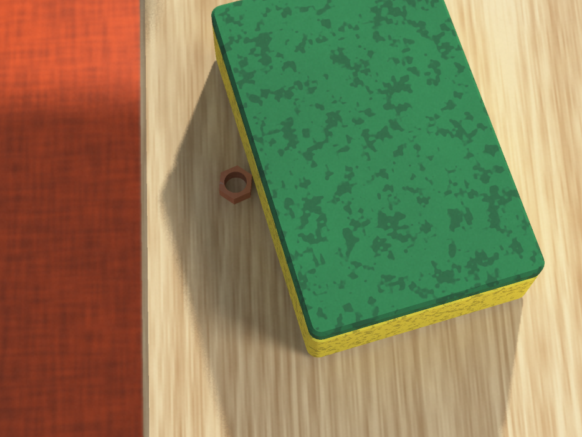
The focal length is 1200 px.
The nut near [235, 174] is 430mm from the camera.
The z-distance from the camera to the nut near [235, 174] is 430mm.
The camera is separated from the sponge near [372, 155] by 400mm.
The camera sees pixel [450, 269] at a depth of 387mm.
